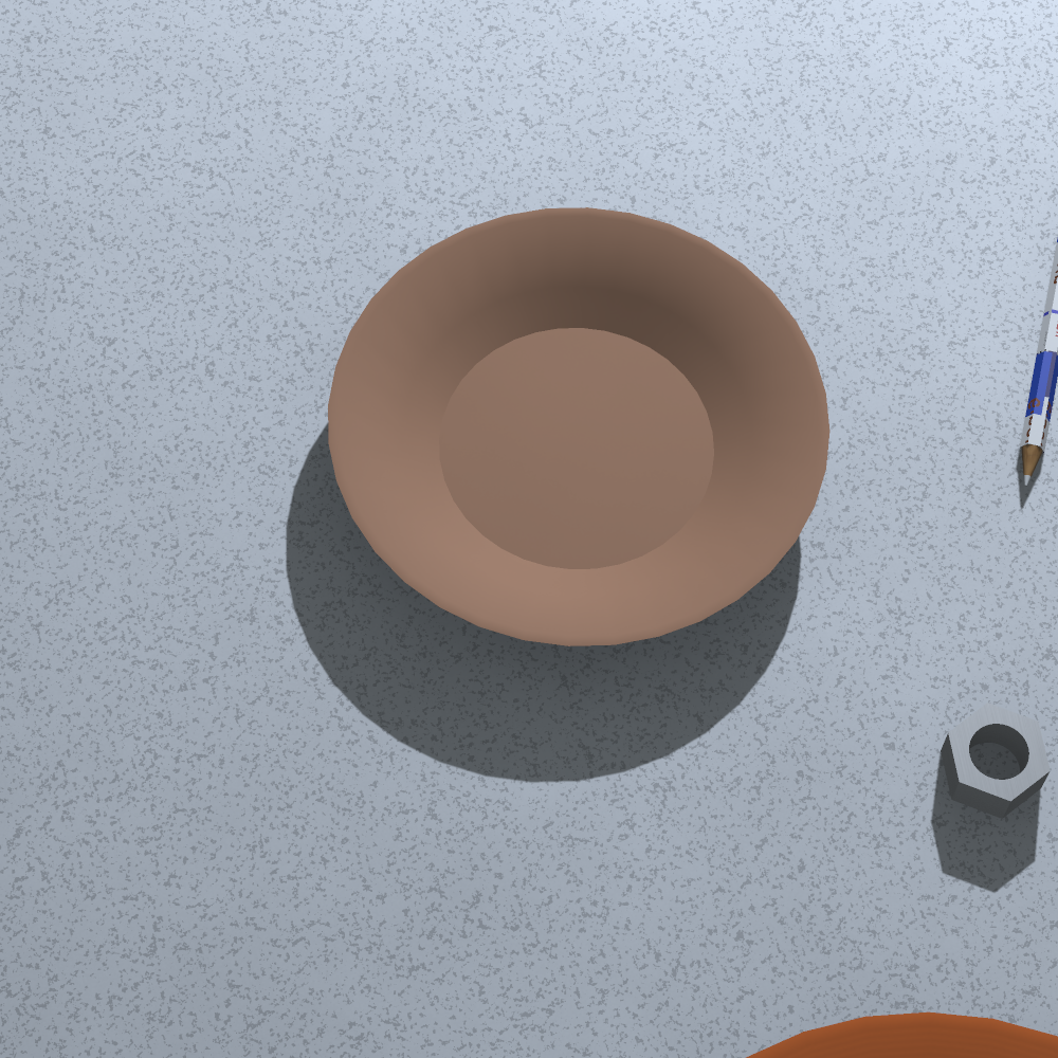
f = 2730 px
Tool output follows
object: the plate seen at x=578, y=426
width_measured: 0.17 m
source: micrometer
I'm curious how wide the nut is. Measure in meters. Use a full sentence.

The width across the nut works out to 0.034 m.

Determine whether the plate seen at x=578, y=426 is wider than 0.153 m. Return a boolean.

True

